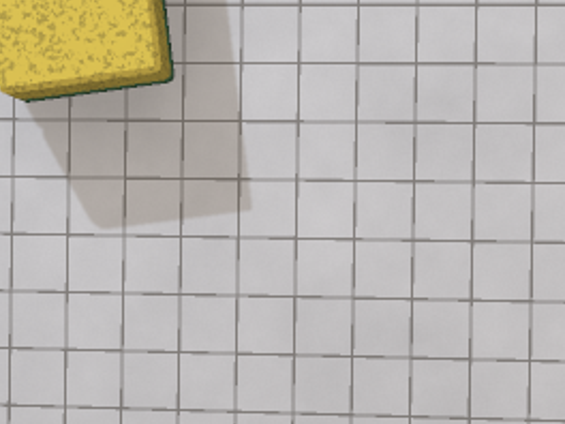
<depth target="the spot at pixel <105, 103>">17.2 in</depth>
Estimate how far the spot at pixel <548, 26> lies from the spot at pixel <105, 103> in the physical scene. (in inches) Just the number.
6.8

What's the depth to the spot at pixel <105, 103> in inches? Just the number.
17.2

